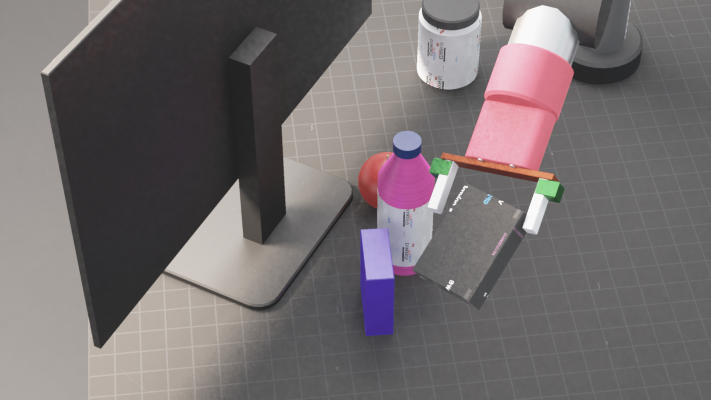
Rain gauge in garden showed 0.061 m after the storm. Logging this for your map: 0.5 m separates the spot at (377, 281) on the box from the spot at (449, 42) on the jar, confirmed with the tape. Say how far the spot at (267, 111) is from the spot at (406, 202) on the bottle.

approximately 0.2 m

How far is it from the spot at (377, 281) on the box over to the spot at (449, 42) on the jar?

0.5 m

